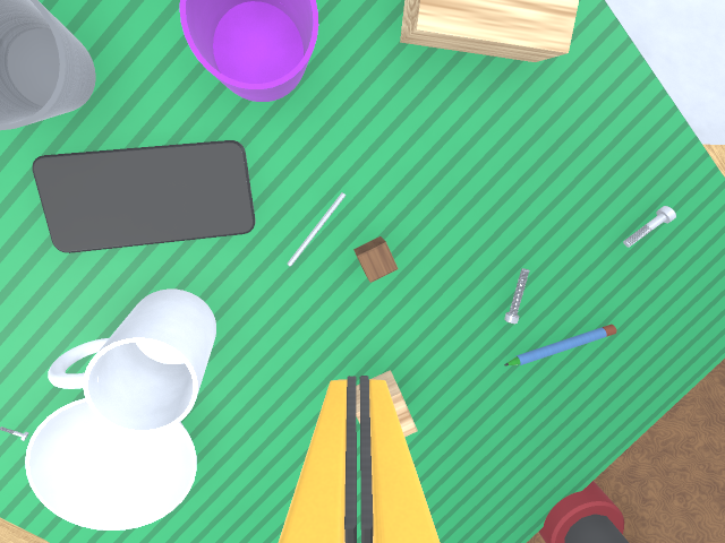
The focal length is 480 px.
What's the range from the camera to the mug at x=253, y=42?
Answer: about 35.3 cm
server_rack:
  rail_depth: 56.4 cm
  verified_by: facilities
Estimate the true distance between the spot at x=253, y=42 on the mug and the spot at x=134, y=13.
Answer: about 8.4 cm
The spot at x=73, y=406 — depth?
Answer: about 37.8 cm
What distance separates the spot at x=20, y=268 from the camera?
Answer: about 37.4 cm
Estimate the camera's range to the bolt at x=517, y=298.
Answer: about 44.5 cm
